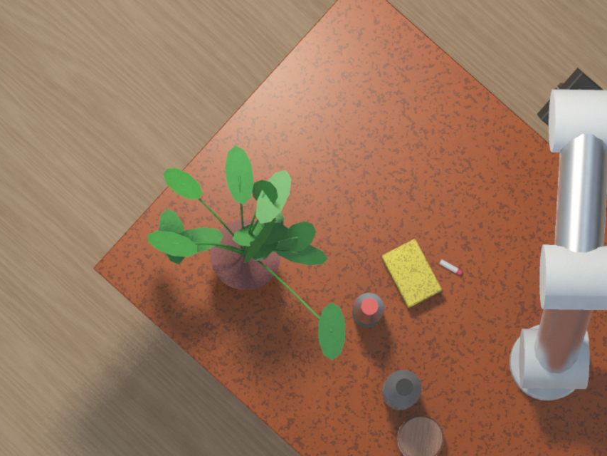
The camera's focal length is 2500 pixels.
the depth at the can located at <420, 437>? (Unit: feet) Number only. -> 14.9
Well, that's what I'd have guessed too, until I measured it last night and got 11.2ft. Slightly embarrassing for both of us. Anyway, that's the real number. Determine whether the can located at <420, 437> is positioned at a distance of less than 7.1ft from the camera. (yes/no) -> No.
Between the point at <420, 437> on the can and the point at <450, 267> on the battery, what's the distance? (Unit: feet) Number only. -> 0.8
